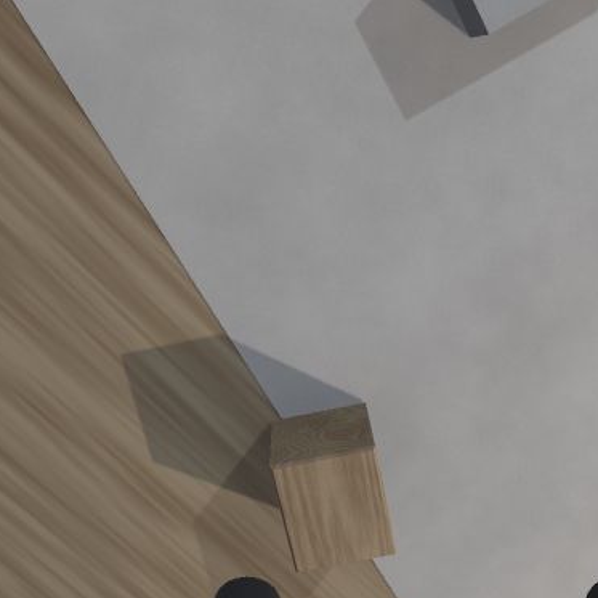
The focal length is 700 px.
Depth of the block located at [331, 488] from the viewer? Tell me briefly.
Maybe 24.9 cm.
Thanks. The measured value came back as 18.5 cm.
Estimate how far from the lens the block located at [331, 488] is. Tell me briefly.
That's 18.5 cm.
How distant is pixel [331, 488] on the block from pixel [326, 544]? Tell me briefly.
I get 1.7 cm.
